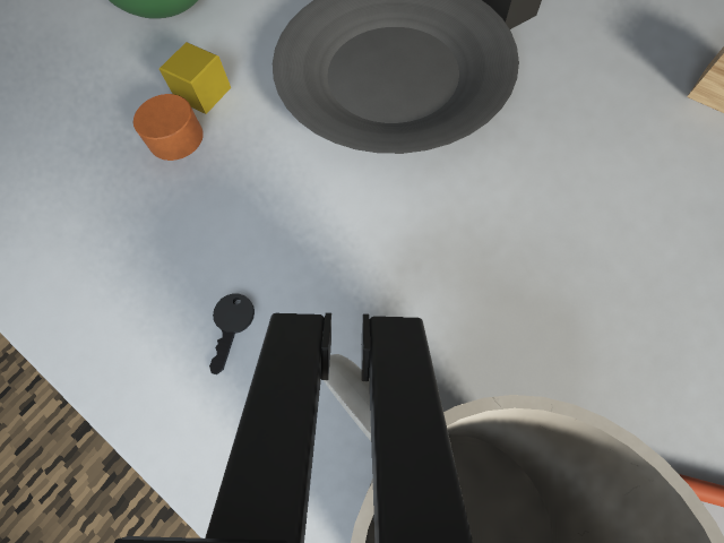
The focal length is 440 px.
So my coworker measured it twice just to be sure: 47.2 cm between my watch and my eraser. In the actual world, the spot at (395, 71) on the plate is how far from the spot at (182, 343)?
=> 20.8 cm
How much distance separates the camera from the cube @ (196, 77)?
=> 25.6 cm
